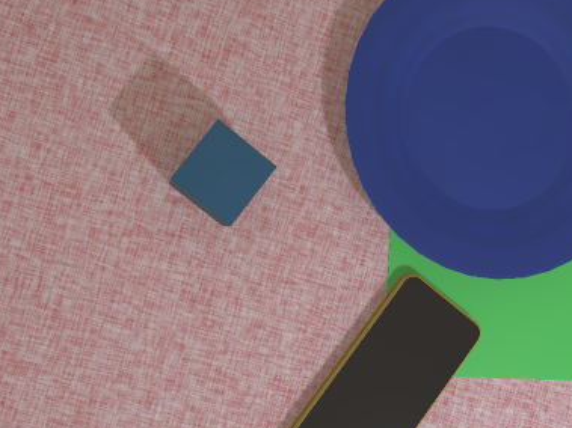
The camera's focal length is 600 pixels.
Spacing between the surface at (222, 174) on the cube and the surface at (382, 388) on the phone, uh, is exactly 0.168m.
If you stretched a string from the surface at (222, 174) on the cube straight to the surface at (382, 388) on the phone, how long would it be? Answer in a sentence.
Between the surface at (222, 174) on the cube and the surface at (382, 388) on the phone, the distance is 0.168m.

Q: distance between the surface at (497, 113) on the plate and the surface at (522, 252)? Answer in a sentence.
A string stretched from the surface at (497, 113) on the plate to the surface at (522, 252) would measure 0.091m.

